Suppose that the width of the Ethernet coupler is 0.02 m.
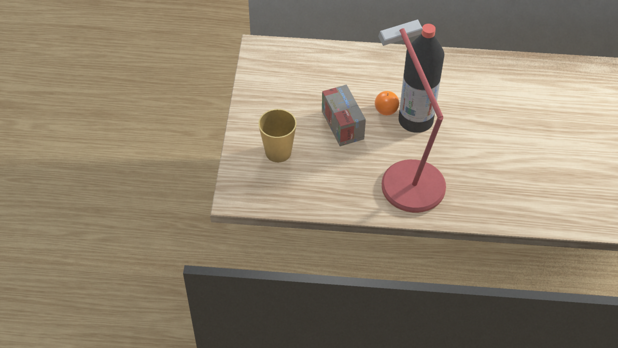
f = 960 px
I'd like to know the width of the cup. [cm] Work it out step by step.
Distance from the camera ≈ 223.6 cm
Edges: (261, 135), (294, 135)
Span in pixels = 294 - 261 = 33 px
Physical span = distance from the camera × span in pixels / focal length = 223.6 × 33 / 960 = 7.7 cm
